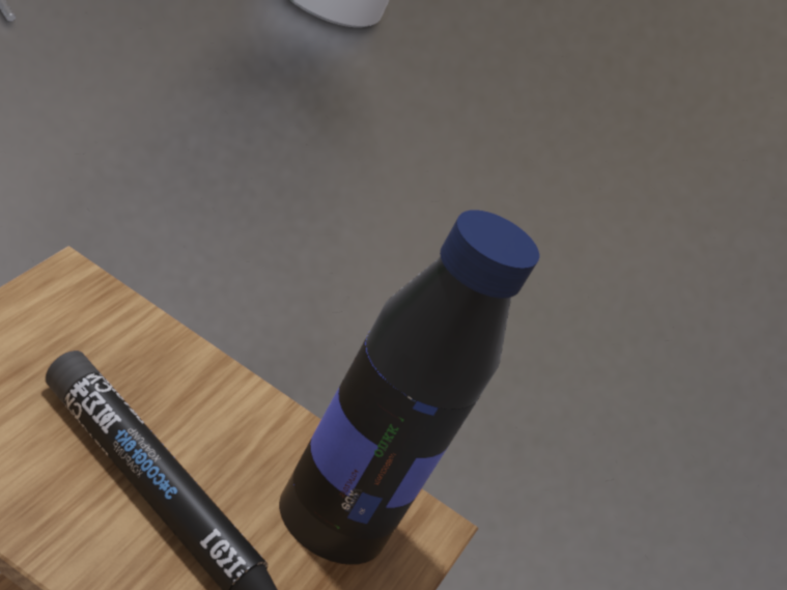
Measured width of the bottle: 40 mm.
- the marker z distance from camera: 452 mm
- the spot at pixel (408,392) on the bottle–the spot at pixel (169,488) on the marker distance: 85 mm
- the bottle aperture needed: 40 mm
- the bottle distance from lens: 429 mm
